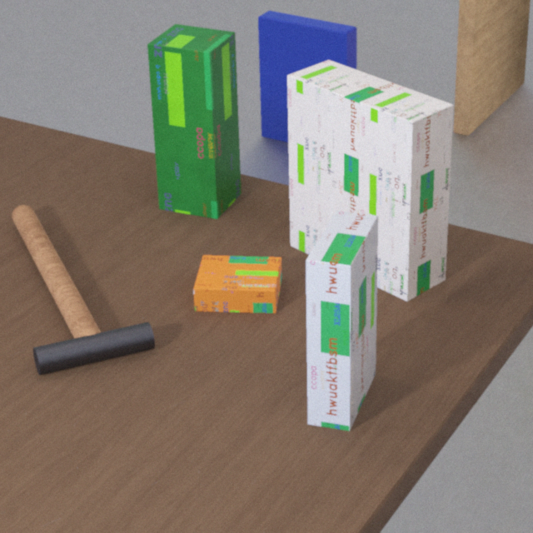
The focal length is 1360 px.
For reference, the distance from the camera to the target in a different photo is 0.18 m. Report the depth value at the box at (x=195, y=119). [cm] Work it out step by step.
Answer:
True size ≈ 21.3 cm
Endpoints: (190, 26), (198, 215)
Apparent size = √((198 - 190)² + (215 - 26)²) = 189 px
Distance = focal length × true size / apparent size = 1360 × 21.3 / 189 = 153.3 cm
